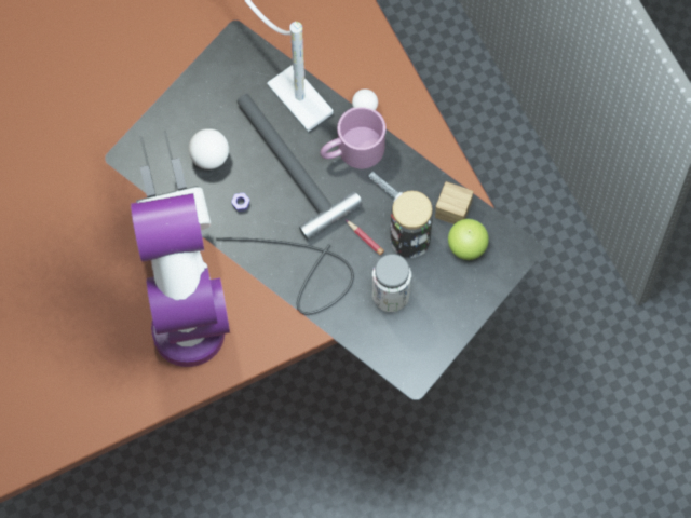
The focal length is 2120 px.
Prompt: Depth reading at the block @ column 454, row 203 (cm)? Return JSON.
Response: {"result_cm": 350}

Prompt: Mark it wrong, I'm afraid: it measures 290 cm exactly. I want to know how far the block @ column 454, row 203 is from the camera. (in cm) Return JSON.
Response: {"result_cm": 290}

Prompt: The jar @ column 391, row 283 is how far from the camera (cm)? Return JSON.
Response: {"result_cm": 279}

